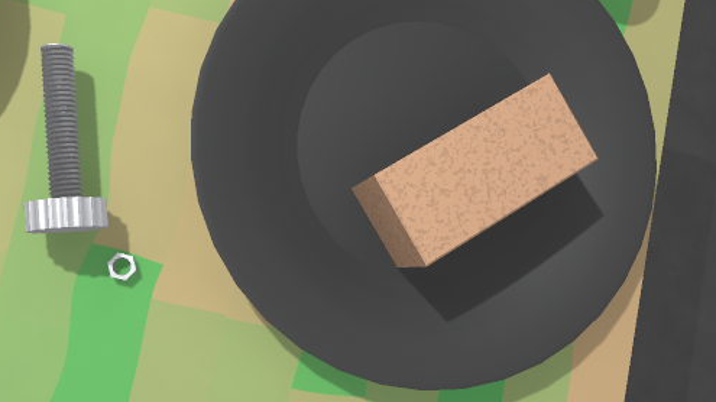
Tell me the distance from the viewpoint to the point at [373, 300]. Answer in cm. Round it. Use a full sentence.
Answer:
Measured from the camera, the point at [373, 300] is 29 cm away.
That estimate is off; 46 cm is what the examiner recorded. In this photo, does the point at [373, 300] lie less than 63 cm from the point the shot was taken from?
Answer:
yep
